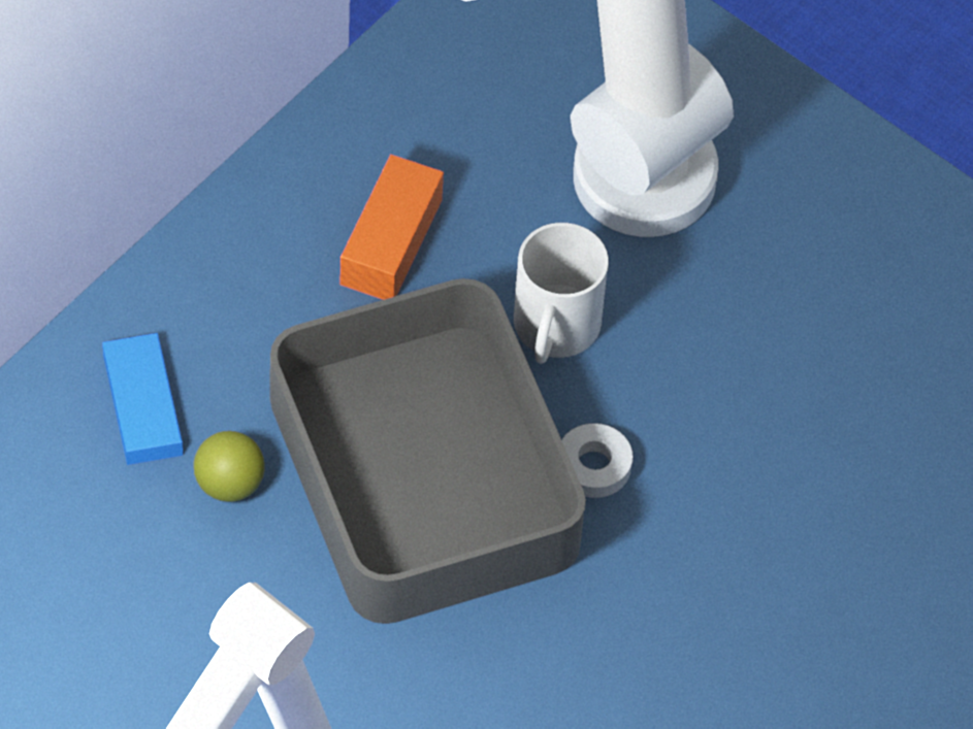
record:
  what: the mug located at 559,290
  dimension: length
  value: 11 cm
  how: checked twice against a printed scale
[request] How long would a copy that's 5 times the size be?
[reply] 55 cm
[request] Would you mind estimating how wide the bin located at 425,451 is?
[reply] 20 cm
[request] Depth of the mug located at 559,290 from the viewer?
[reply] 381 cm
